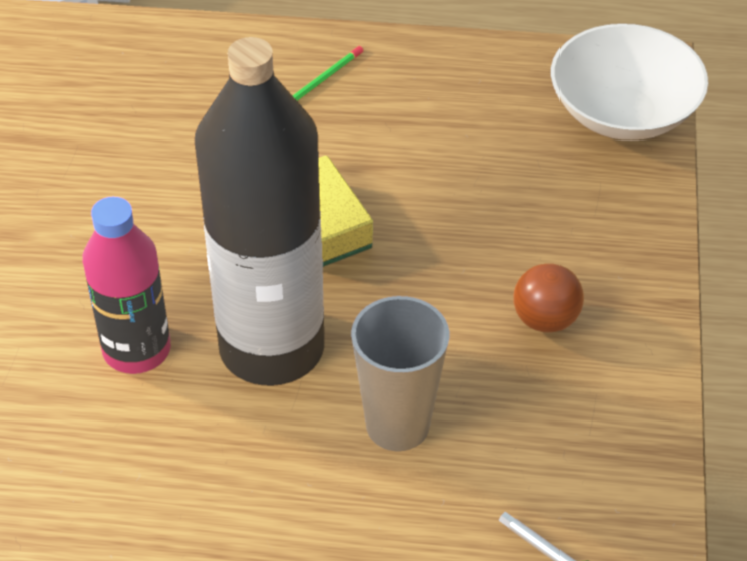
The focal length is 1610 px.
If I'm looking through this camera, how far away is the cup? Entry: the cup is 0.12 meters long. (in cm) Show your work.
Physical size ~ 12.0 cm (as stated)
Edge pixels: (400, 296), (400, 450)
Apparent size = 450 - 296 = 154 px
Distance from the camera = focal length * physical size / apparent size = 1610 * 12.0 / 154 = 125.5 cm
